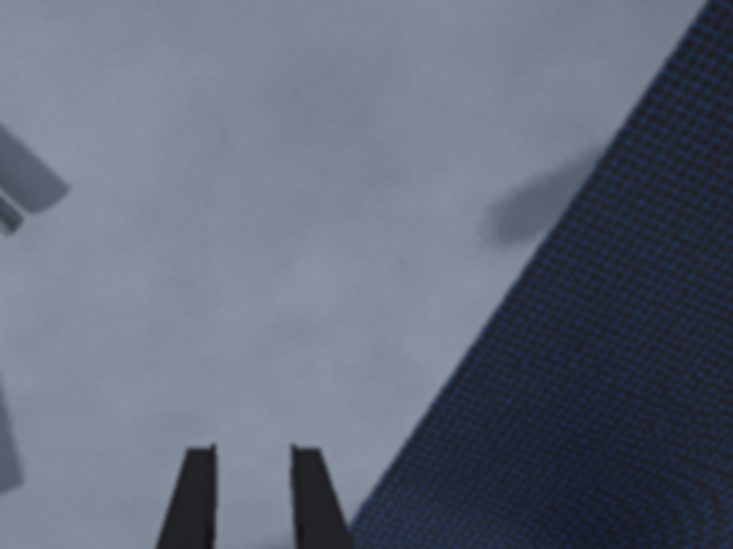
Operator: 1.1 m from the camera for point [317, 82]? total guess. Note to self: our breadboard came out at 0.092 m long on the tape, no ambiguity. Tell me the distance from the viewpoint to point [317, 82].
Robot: Roughly 0.173 m
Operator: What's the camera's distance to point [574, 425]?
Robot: Roughly 1.373 m
